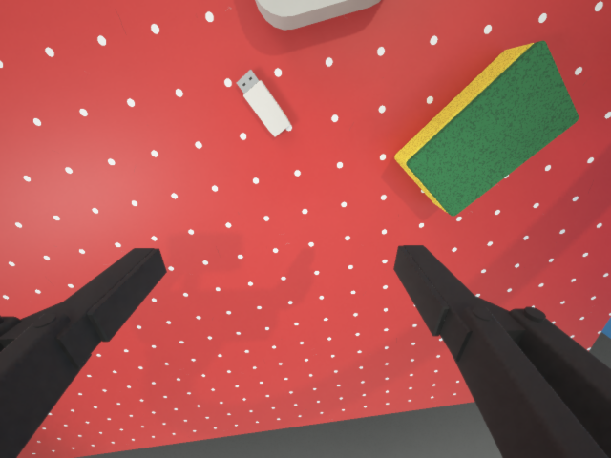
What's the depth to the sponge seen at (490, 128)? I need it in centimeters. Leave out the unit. 16.8
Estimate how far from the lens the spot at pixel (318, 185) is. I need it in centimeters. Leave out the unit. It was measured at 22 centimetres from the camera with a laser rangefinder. 22
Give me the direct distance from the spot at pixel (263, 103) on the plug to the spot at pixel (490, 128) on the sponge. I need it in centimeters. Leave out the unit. 16.9
